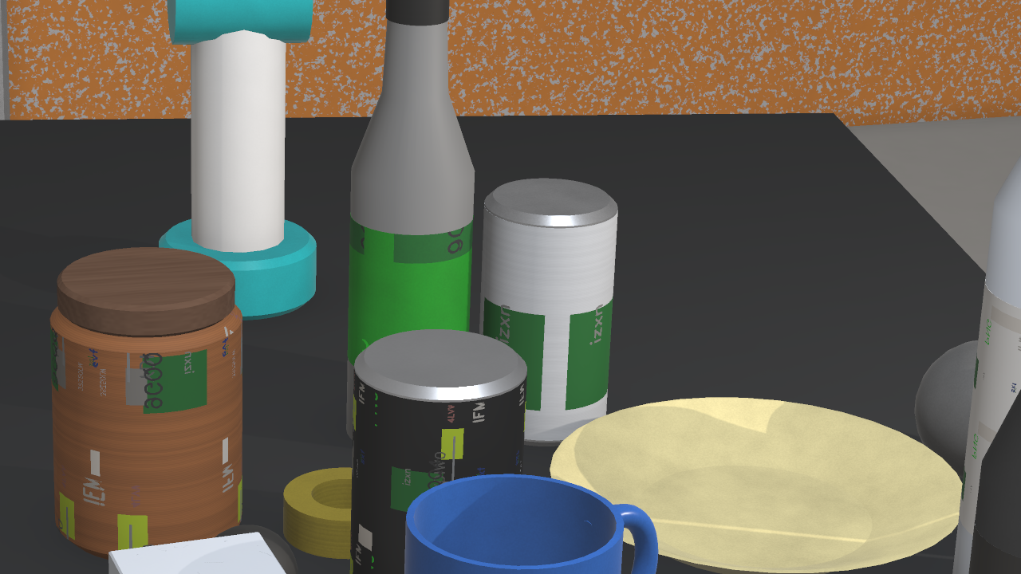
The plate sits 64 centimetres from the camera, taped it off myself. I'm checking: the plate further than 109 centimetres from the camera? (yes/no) No
